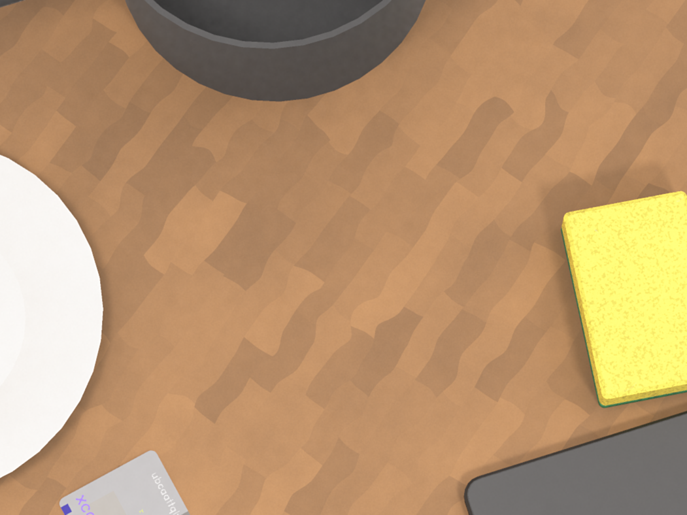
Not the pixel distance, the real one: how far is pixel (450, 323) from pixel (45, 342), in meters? 0.2
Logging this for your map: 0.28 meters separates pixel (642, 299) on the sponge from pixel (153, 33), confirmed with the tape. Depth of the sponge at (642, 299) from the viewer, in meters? 1.41
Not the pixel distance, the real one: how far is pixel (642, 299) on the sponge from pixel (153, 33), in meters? 0.28
